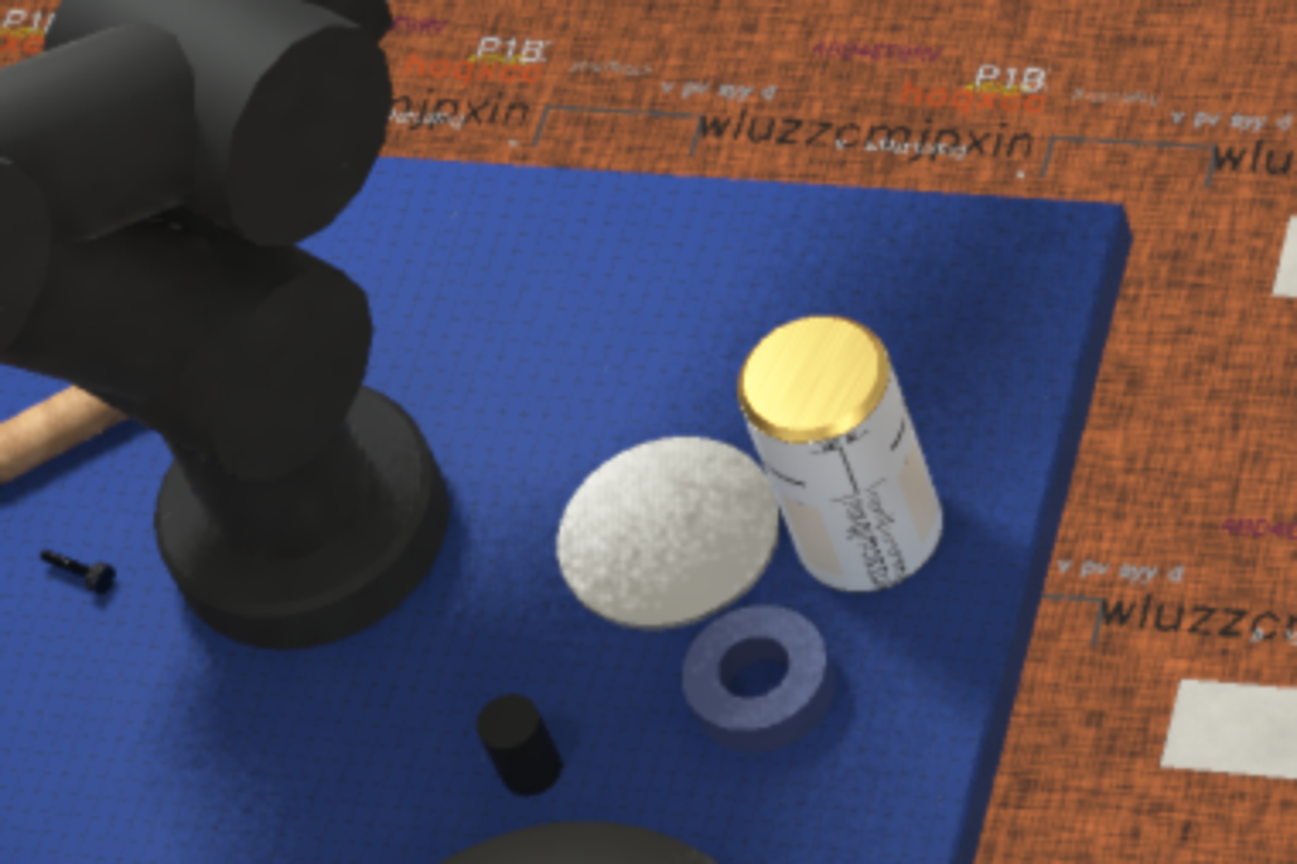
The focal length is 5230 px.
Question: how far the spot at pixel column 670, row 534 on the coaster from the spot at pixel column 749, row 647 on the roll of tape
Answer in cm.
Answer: 8 centimetres

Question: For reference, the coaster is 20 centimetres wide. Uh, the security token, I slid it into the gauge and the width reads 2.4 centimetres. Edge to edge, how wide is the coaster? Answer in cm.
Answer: 20 centimetres

